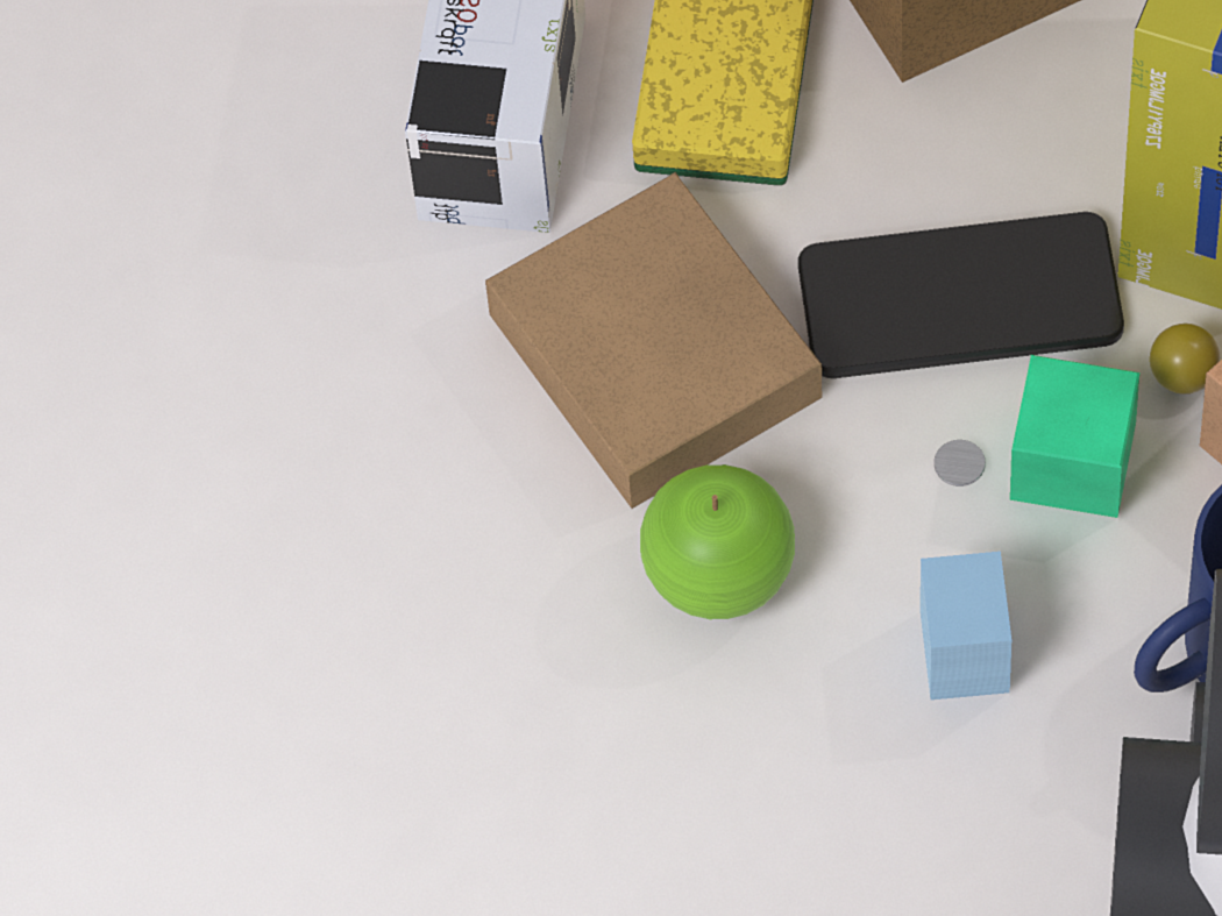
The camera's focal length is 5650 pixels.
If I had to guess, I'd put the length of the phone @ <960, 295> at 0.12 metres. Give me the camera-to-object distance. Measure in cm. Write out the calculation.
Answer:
Physical span ≈ 14.3 cm
Endpoints: (804, 313), (1115, 276)
Apparent span = √((1115 - 804)² + (313 - 276)²) = 313 px
Depth = focal length × physical span / apparent span = 5650 × 14.3 / 313 = 258.1 cm
